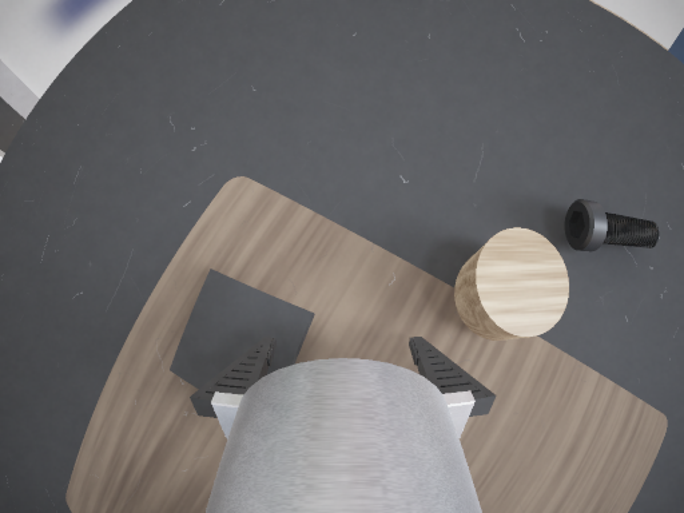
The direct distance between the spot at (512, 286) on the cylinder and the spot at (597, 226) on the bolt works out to 7.5 cm.
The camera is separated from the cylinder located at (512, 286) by 11.8 cm.
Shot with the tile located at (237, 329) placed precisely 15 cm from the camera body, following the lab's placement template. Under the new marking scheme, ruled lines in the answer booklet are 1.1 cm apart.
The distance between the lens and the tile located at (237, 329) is 15 cm.
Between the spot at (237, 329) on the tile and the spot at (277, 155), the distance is 11.2 cm.
